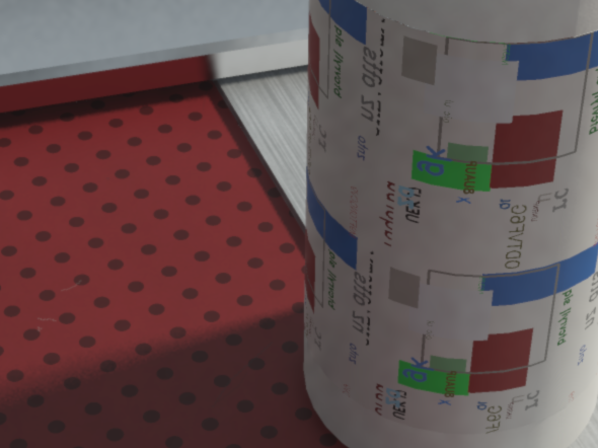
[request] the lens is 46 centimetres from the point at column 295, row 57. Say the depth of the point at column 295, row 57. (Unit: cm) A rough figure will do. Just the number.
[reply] 46
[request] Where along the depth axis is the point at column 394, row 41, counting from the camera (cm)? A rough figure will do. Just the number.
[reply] 30
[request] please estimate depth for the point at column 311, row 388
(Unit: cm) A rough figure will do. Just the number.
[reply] 38
